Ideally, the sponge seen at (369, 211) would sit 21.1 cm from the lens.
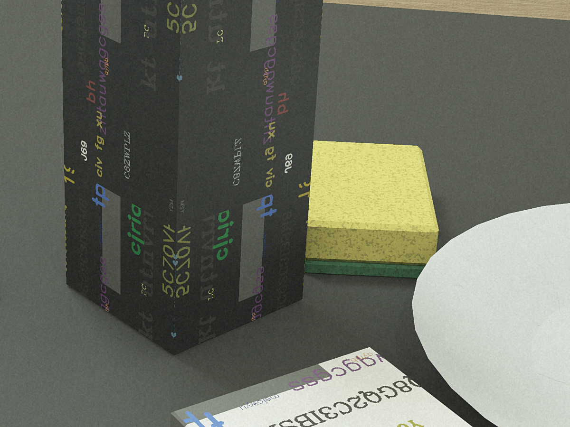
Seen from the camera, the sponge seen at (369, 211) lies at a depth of 58.5 cm.
